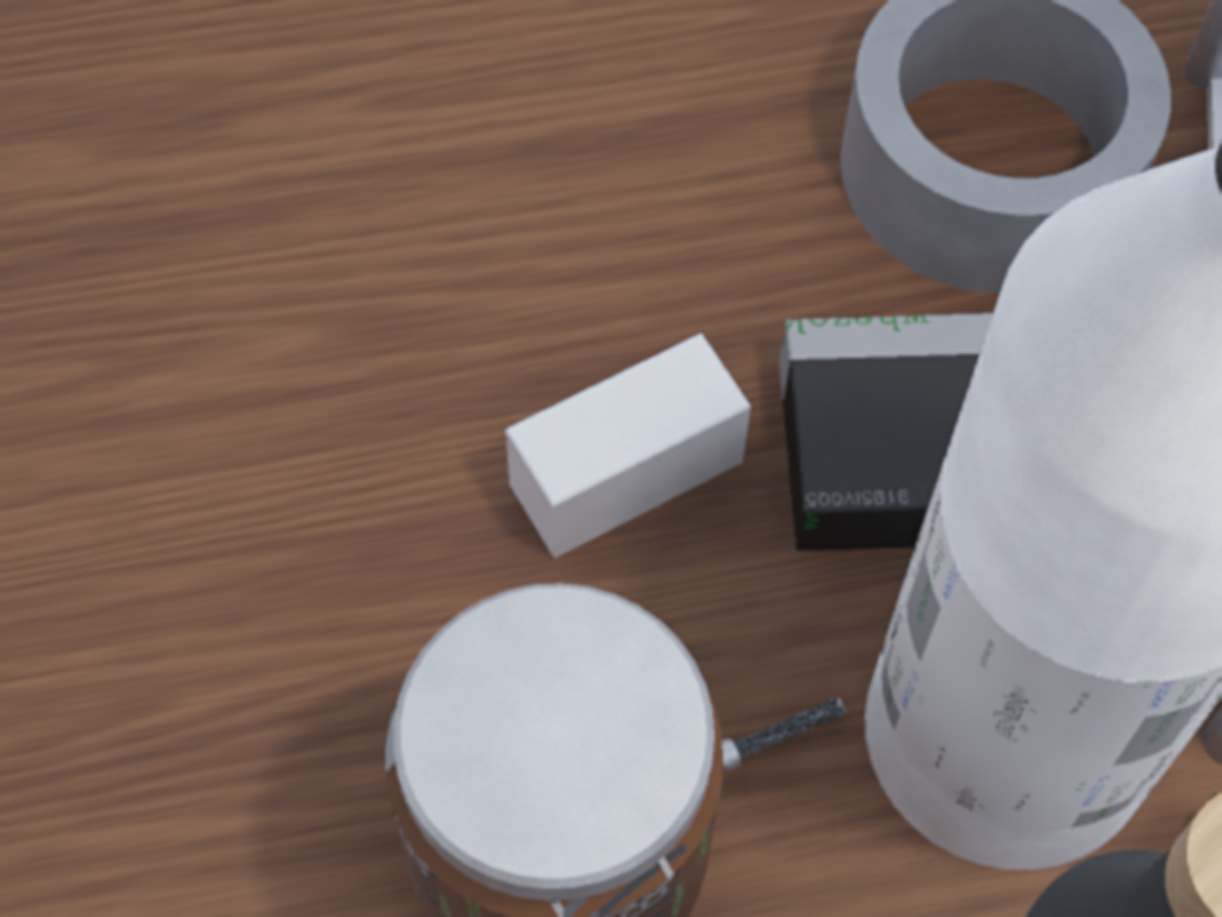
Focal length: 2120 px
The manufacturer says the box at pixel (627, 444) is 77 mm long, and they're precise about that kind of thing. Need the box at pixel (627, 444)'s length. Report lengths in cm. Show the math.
Real span ≈ 7.7 cm (as stated)
There's nothing to calculate: the length is 7.7 cm.
